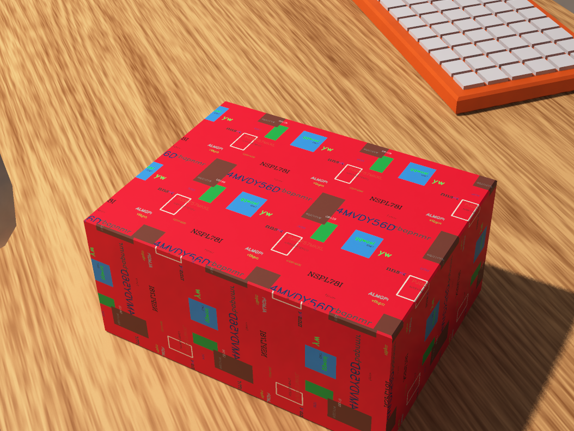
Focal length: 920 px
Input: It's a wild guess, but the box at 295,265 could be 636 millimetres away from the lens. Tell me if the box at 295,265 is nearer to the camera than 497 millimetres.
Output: yes
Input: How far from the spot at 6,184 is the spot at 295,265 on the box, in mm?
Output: 177
